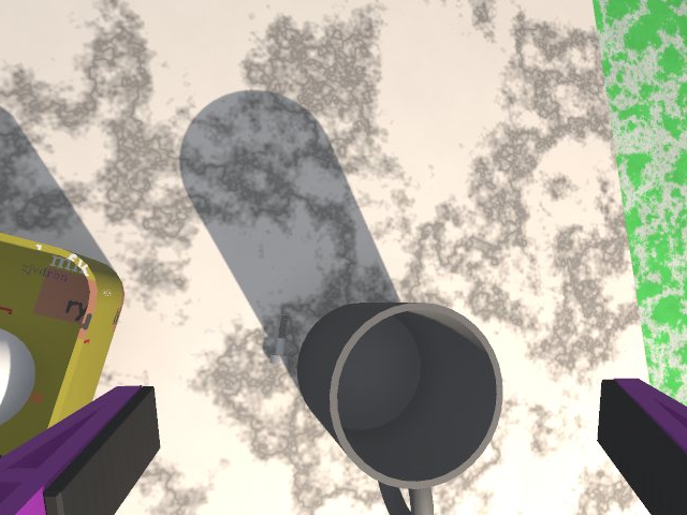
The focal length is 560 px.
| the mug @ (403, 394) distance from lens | 0.326 m. |
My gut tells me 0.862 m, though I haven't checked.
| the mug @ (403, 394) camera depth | 0.326 m. |
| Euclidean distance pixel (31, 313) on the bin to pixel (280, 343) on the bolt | 0.123 m. |
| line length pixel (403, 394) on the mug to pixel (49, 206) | 0.214 m. |
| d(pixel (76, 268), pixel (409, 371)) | 0.186 m. |
